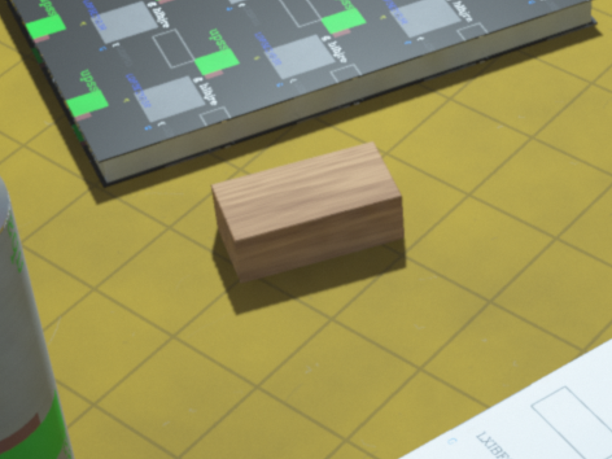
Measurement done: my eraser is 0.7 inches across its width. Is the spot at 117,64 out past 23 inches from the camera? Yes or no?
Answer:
yes
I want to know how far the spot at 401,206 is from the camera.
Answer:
27.7 inches
